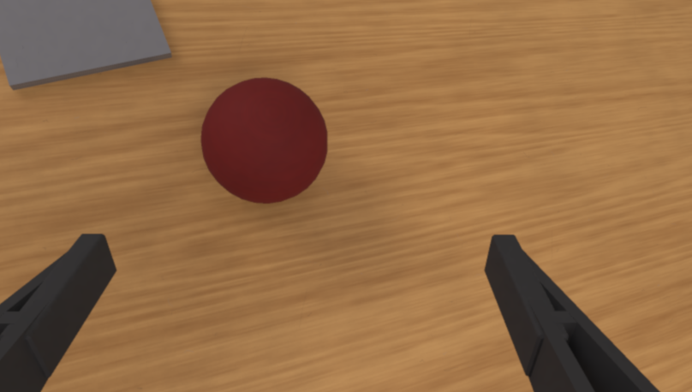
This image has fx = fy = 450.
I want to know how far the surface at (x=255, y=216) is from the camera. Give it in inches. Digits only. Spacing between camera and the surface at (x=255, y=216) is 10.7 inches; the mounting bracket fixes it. 10.7
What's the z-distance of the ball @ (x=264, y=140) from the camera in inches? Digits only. 8.6
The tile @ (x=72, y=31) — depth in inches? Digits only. 10.7
